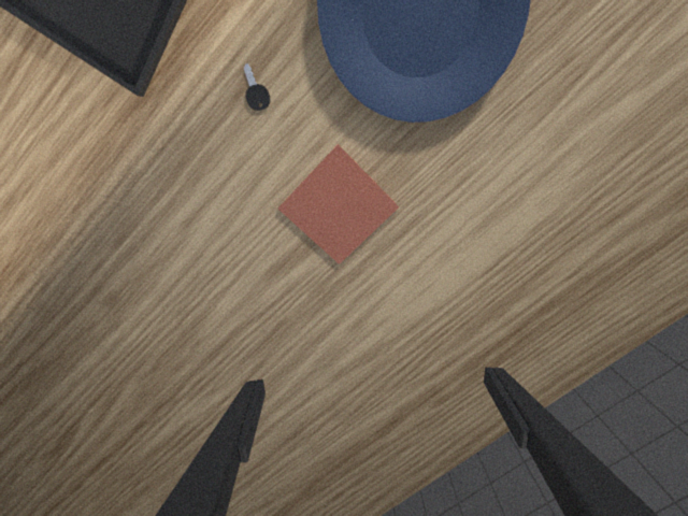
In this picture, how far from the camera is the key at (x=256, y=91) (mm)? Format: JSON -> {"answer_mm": 358}
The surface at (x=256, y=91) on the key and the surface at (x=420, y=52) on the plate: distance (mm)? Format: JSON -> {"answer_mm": 166}
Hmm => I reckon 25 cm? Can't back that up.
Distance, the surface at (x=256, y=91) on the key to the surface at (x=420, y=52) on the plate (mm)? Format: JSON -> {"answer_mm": 166}
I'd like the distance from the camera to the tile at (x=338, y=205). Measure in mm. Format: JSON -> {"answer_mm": 397}
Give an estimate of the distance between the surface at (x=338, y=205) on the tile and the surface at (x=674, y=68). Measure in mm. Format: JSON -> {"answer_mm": 367}
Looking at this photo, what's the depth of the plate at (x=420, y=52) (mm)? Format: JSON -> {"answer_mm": 348}
